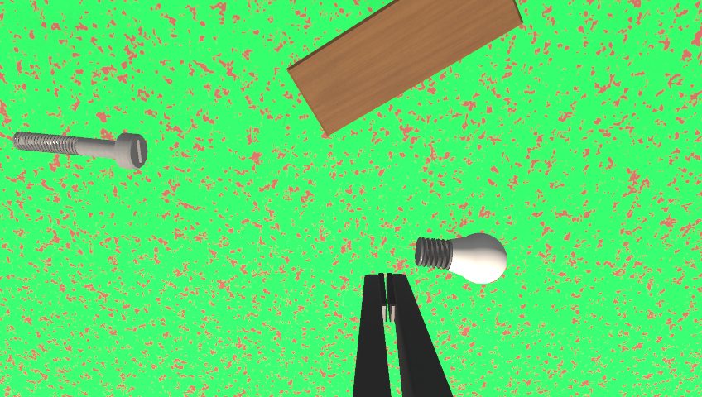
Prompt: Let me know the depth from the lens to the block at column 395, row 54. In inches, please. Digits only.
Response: 5.2

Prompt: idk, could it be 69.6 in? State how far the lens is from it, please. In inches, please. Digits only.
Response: 5.2

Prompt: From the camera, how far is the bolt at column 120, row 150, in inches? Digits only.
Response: 6.1

